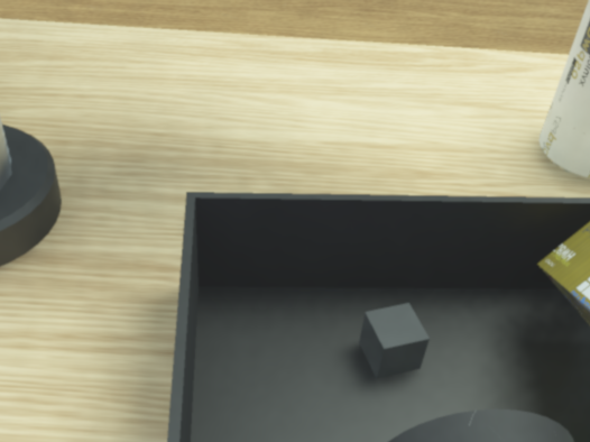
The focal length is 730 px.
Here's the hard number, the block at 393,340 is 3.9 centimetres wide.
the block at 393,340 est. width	3.9 centimetres.
